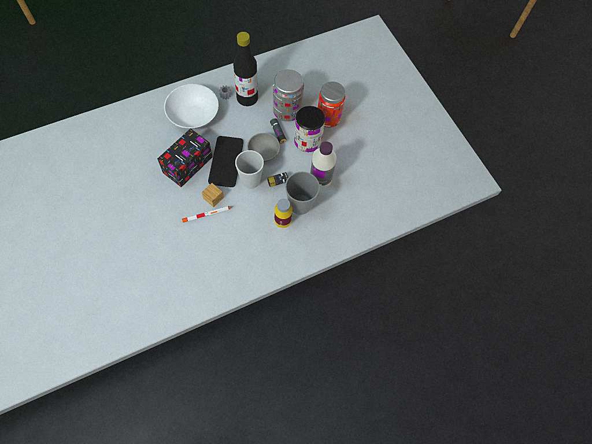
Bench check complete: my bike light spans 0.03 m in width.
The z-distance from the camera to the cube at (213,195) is 1.27 m.
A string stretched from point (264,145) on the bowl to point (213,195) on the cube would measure 0.21 m.
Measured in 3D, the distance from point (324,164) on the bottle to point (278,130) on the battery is 0.21 m.
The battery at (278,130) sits 1.37 m from the camera.
